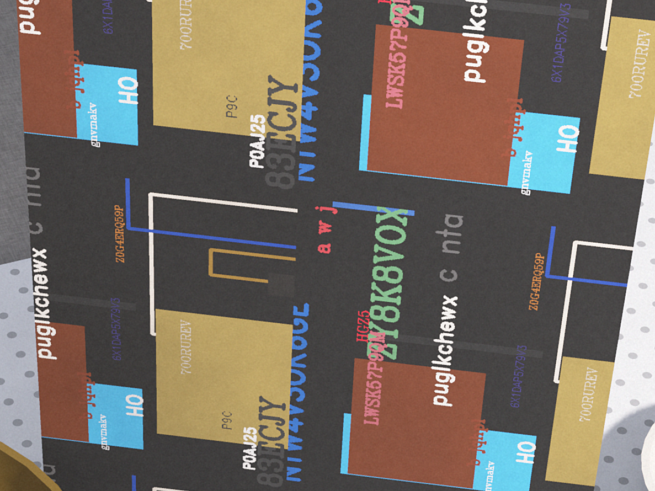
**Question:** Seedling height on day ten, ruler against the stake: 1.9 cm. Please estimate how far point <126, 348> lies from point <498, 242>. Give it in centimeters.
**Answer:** 13.4 cm

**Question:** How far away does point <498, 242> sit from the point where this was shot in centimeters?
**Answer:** 72.2 cm

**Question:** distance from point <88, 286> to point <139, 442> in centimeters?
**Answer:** 7.1 cm

